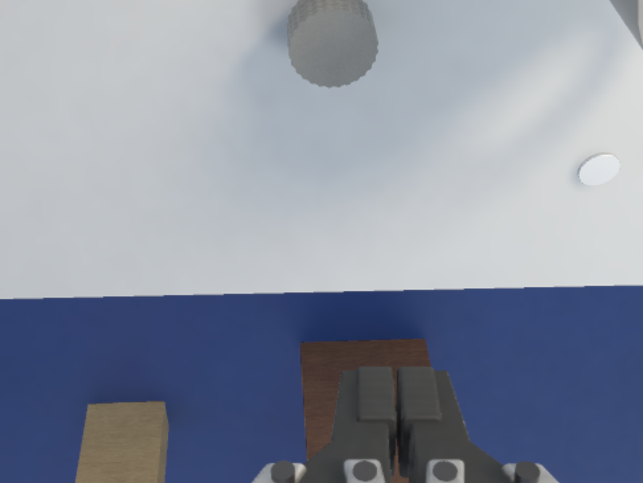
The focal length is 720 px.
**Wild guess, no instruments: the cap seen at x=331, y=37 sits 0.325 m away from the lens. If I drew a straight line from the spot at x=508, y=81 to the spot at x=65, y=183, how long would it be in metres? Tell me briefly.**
0.188 m

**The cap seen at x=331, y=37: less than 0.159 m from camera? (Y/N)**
N

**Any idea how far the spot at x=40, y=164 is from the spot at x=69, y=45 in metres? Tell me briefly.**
About 0.06 m, straight-line.

